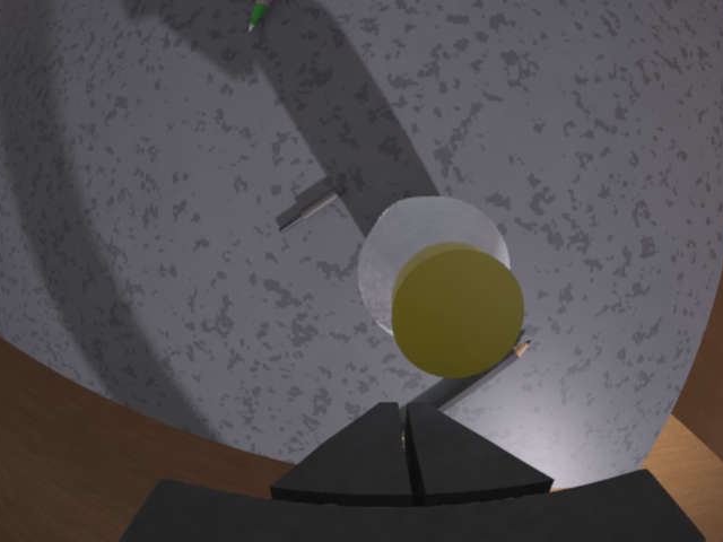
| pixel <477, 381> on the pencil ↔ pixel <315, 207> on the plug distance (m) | 0.154 |
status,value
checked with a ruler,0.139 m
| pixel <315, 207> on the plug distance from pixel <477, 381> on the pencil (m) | 0.139 |
